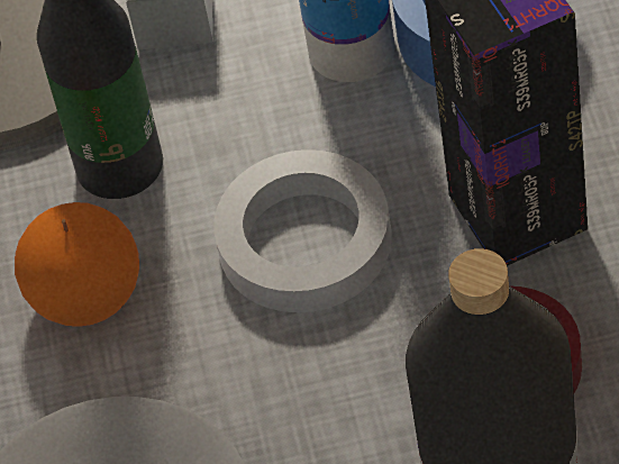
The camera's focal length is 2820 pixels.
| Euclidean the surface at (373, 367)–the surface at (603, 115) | 25 centimeters. |
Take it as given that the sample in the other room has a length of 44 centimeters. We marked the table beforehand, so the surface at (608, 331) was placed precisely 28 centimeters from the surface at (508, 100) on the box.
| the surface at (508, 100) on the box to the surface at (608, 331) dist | 28 centimeters. |
